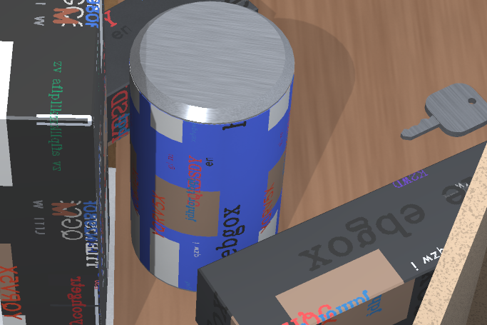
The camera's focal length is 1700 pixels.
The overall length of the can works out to 0.113 m.
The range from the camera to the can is 0.664 m.
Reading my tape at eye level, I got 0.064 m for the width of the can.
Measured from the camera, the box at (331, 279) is 0.705 m away.
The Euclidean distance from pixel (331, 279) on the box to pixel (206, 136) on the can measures 0.09 m.
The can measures 0.064 m across.
